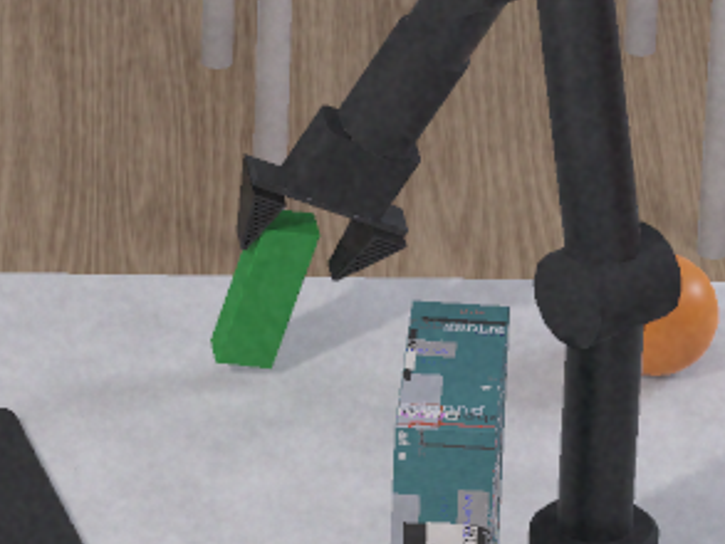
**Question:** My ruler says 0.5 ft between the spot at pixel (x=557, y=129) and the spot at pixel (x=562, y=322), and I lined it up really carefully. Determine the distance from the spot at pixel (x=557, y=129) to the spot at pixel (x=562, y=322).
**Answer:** 0.5 ft

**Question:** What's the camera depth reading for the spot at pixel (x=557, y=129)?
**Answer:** about 17.3 ft

